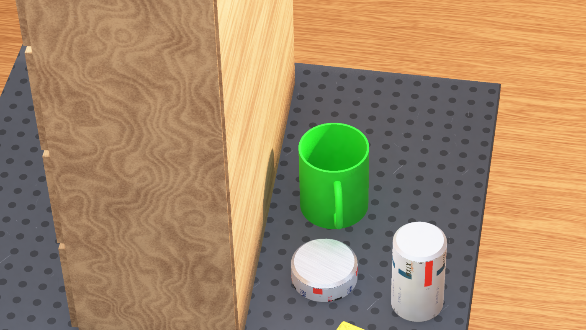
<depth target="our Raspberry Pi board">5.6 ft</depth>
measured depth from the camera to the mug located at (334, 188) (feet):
7.4
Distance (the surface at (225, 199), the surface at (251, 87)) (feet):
0.5
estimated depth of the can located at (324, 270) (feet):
7.3
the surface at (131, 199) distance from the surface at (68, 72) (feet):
0.6
